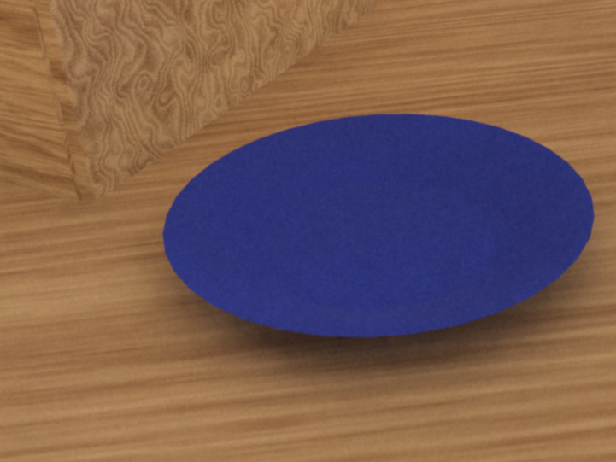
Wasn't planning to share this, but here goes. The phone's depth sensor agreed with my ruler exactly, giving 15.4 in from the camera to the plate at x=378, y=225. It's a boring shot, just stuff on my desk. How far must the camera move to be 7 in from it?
It works out to 8.4 in.
